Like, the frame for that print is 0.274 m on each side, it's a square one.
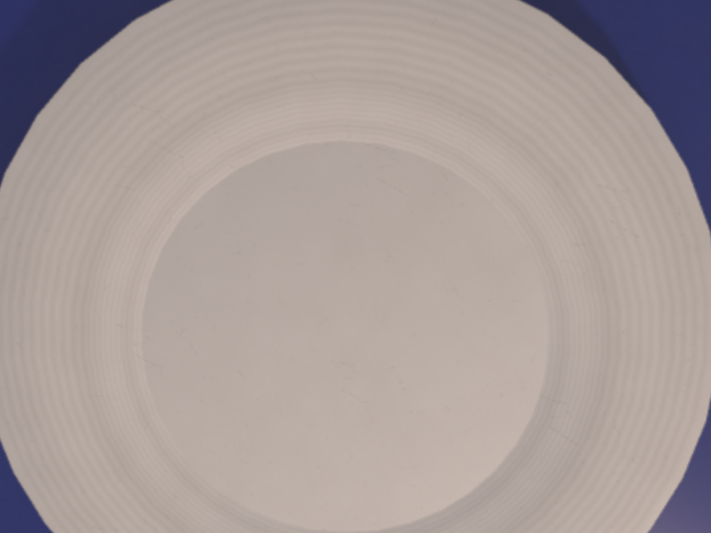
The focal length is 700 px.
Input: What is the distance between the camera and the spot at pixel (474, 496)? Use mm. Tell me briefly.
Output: About 250 mm.
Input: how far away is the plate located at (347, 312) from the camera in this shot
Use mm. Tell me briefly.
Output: It's about 239 mm away.
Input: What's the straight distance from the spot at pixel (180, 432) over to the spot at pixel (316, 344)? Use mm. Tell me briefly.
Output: 60 mm or so.
